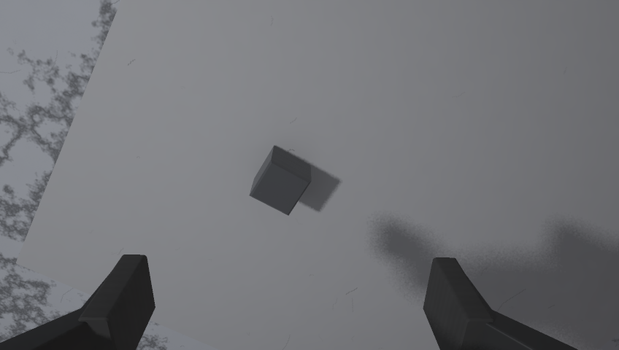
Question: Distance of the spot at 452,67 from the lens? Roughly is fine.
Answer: 9 in

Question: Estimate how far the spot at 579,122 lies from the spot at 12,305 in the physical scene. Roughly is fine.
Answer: 18 in

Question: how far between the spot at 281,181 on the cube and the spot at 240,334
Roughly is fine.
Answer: 6 in

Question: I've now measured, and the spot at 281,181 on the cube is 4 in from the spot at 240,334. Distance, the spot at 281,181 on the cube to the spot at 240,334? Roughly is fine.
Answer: 4 in

